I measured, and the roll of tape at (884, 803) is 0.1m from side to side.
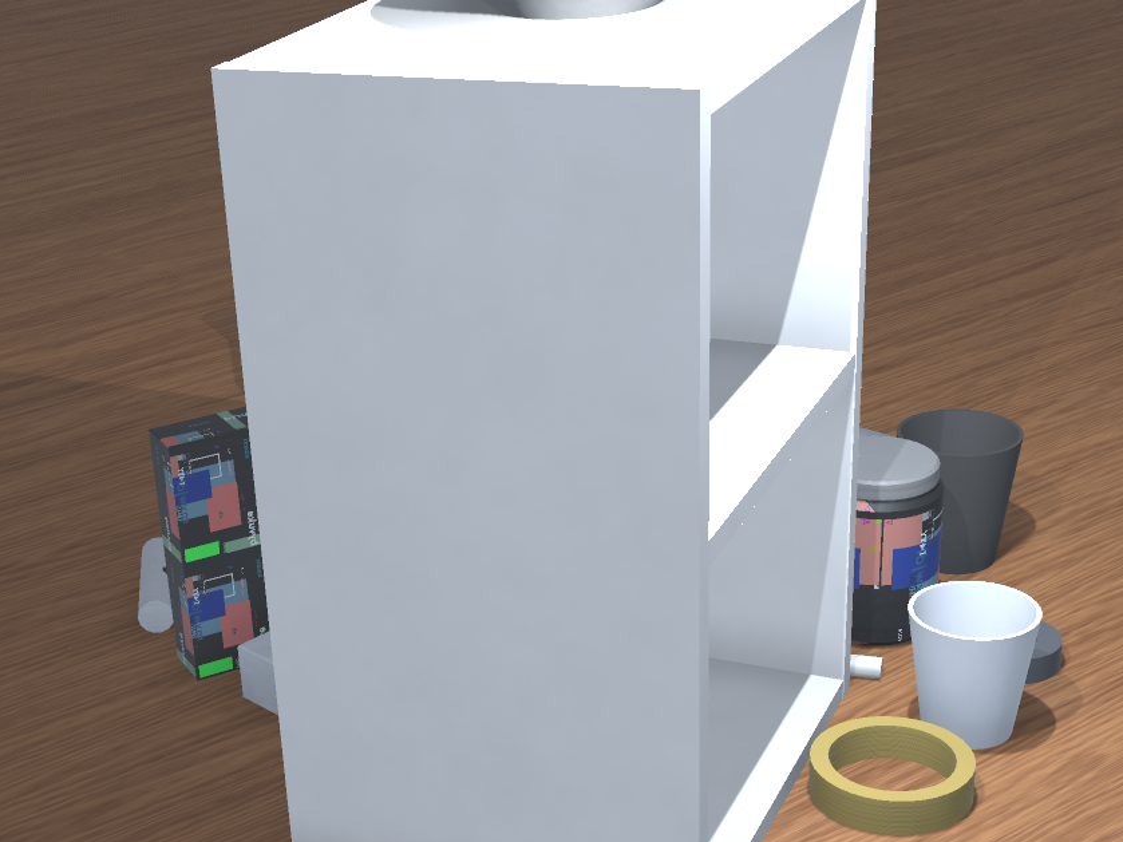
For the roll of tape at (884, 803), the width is 0.1m.
